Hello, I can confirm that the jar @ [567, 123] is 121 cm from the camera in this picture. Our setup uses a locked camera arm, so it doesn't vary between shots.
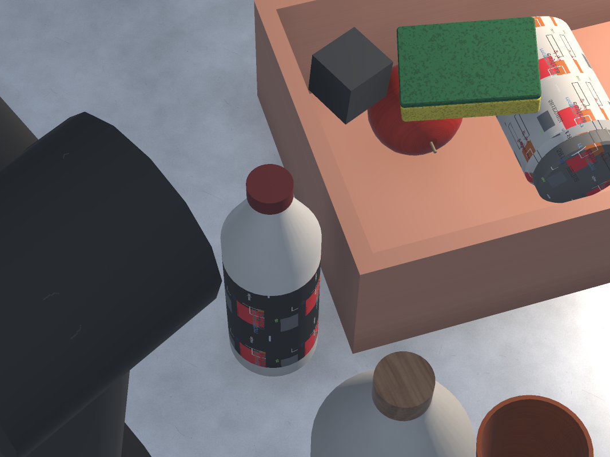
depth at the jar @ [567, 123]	121 cm
